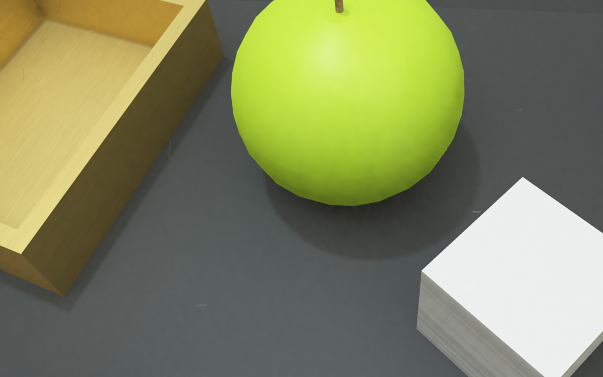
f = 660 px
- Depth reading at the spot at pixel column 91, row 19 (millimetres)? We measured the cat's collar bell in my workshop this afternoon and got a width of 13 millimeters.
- About 304 millimeters
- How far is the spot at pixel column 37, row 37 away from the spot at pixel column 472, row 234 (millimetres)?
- About 232 millimeters
